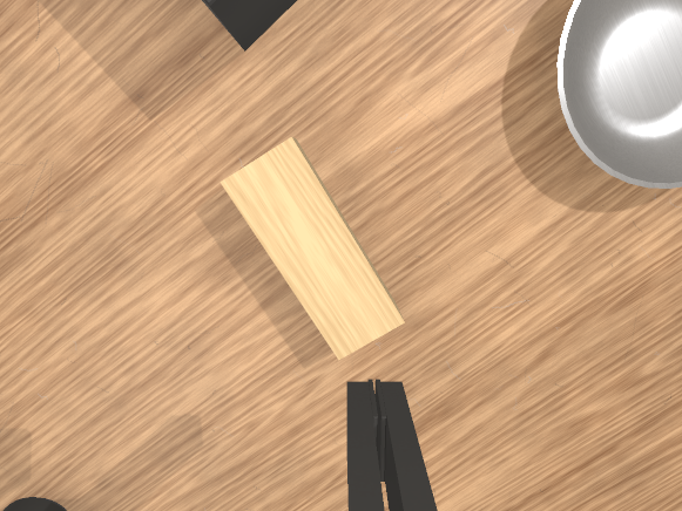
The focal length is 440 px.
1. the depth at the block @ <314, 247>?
Somewhere near 238 millimetres.
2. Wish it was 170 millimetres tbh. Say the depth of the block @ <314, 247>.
Depth: 238 millimetres.
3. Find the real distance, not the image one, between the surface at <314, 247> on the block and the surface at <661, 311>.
It's about 236 millimetres.
